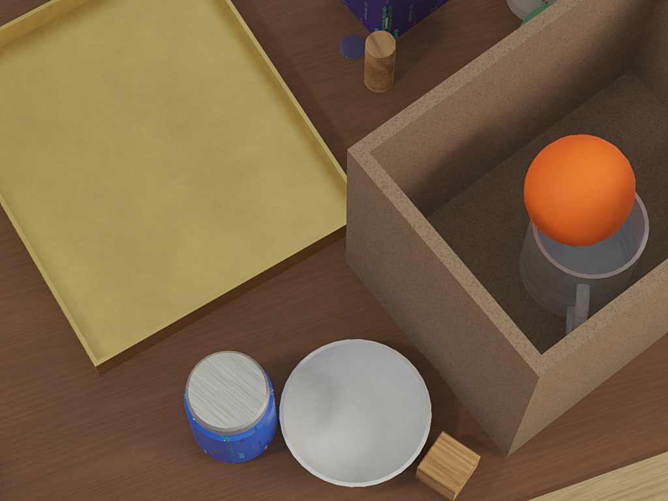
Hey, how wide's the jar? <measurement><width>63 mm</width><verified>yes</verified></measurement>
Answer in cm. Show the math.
Physical span ≈ 6.3 cm, as given
No estimate is needed, so the answer is 6.3 cm.
